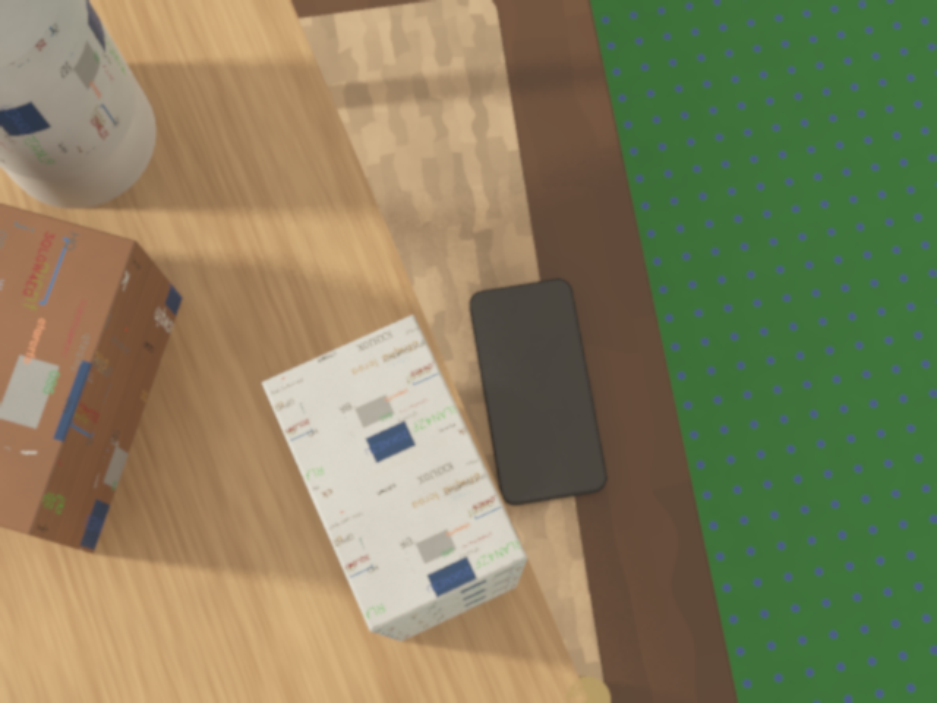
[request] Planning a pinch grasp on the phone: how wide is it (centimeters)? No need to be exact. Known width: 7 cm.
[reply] It's 7 cm, as stated.
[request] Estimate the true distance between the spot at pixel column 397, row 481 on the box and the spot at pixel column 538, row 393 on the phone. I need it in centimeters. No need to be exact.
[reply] 47 cm
